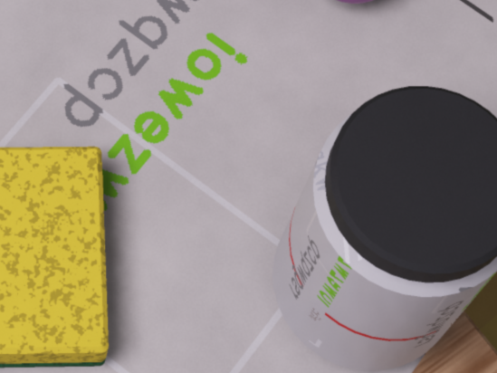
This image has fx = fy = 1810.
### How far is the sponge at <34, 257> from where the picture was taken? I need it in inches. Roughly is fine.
29

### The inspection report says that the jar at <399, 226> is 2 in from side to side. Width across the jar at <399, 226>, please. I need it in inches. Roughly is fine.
2

